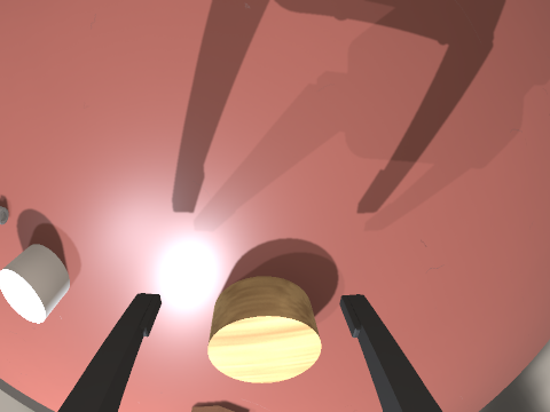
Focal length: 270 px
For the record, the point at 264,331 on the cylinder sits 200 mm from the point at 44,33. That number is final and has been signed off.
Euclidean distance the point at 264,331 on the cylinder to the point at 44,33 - 200 mm
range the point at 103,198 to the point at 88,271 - 56 mm
